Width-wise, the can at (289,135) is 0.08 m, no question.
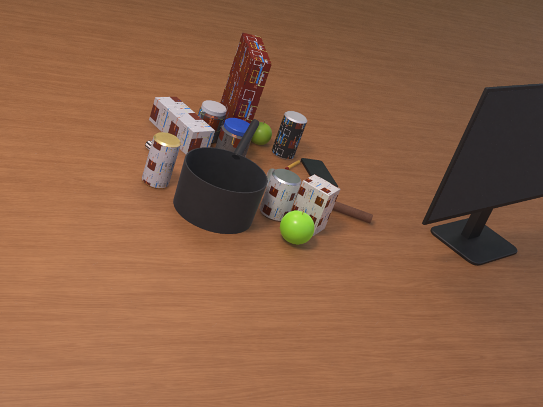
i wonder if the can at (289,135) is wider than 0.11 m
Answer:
No.
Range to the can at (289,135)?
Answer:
About 3.1 m.
